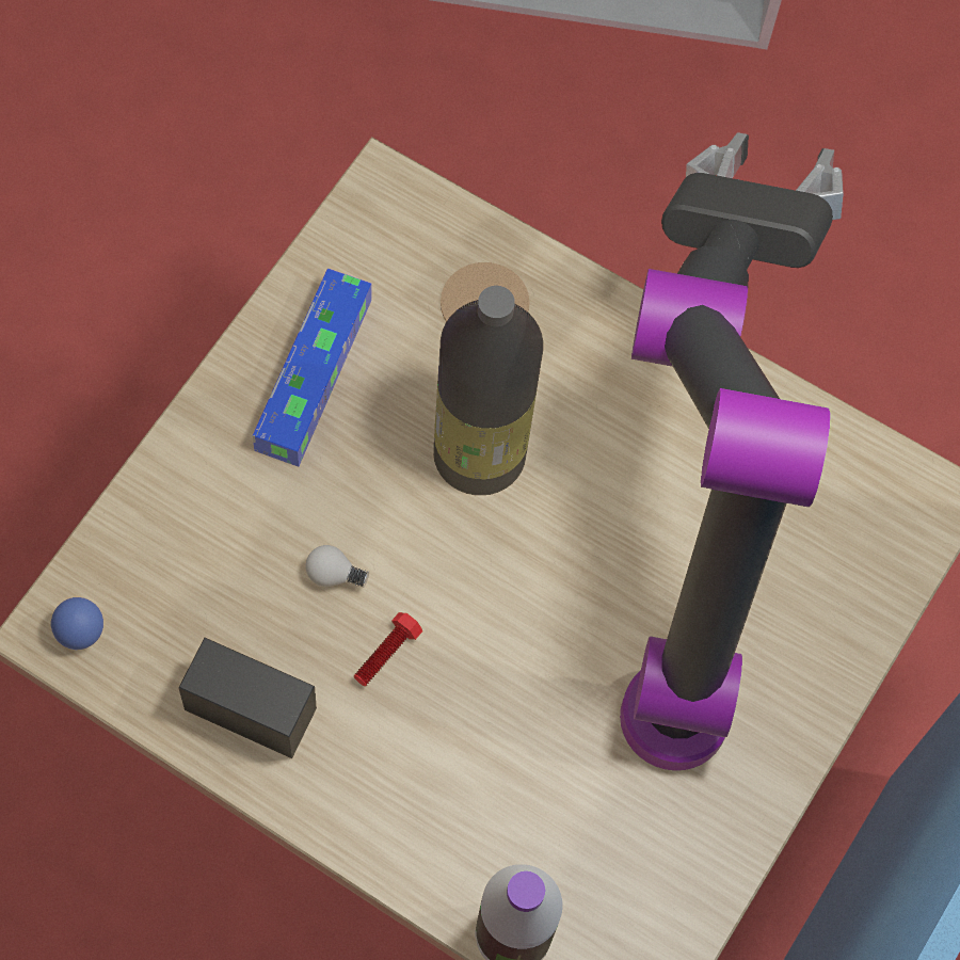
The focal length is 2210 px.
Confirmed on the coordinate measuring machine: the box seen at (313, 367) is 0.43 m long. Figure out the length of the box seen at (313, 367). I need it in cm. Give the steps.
Physical size ~ 43.0 cm (your figure)
Answer: 43.0 cm
